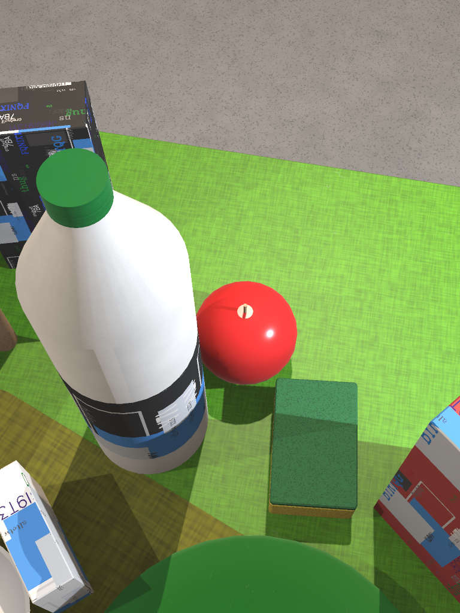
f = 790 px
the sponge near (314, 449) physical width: 6 cm
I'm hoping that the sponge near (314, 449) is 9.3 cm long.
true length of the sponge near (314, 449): 9.7 cm
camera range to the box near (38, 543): 49.4 cm
